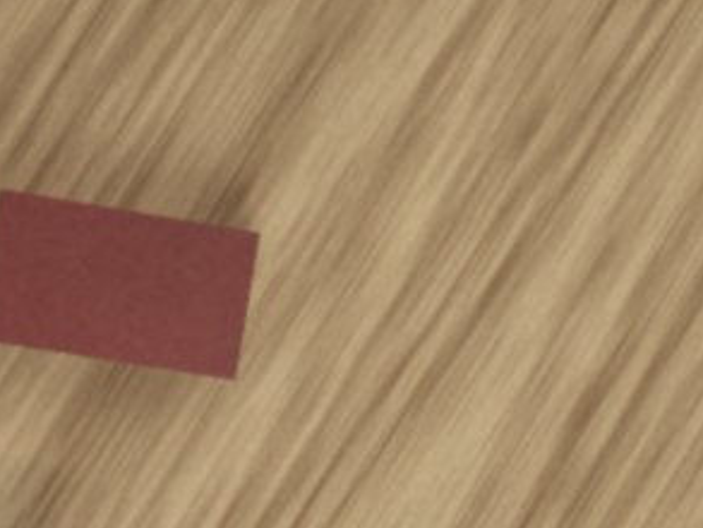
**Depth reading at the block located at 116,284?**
It's roughly 0.218 m from the lens.

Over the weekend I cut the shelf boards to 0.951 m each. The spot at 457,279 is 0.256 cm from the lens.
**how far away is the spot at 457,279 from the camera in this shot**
I think there's been a mix-up: it looks like 0.256 m, not 0.256 cm.

